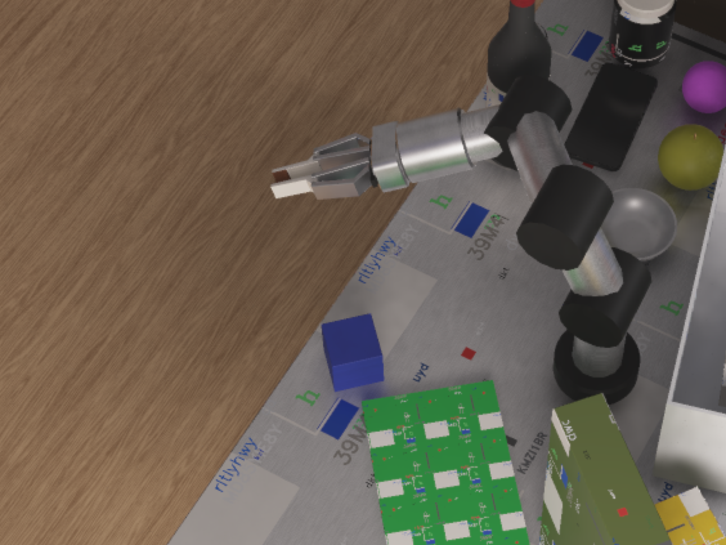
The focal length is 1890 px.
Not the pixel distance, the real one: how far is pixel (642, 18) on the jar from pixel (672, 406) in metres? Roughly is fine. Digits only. 0.6
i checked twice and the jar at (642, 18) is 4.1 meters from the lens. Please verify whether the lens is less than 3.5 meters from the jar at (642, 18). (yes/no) no
